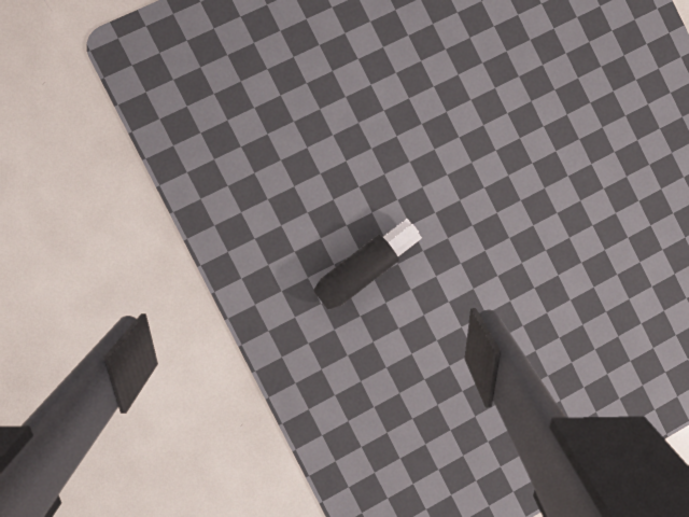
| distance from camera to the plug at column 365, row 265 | 7.5 in |
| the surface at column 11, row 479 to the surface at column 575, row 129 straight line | 9.9 in |
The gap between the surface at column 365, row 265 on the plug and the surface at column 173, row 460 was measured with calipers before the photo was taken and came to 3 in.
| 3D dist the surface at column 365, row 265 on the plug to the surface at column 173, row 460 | 3 in |
